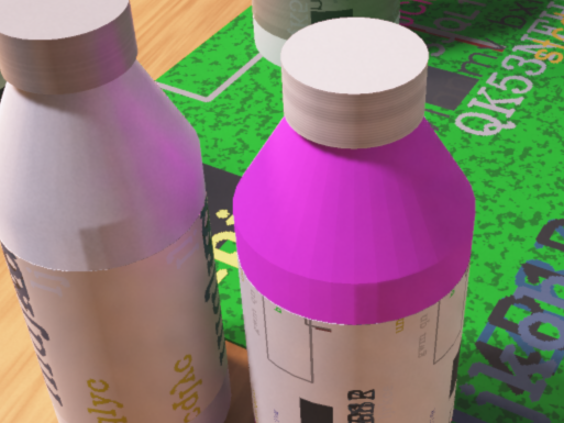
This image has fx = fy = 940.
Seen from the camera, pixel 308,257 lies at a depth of 19.7 centimeters.
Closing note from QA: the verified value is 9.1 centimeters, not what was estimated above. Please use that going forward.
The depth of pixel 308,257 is 9.1 centimeters.
